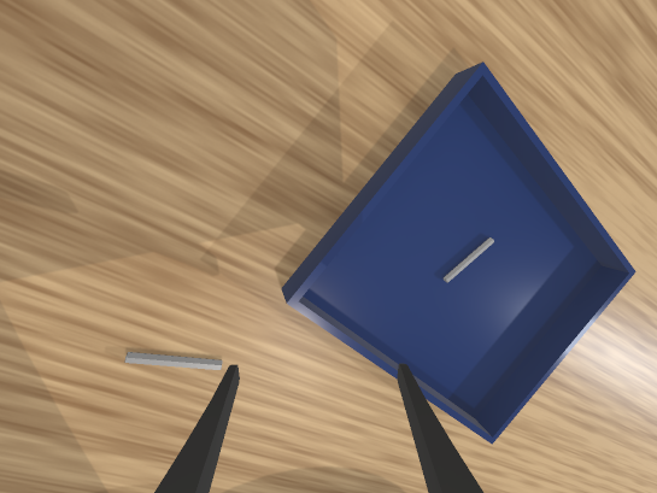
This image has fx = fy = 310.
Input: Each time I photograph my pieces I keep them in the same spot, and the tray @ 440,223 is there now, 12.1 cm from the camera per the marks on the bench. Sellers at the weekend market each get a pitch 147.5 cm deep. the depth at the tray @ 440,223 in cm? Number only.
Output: 12.1
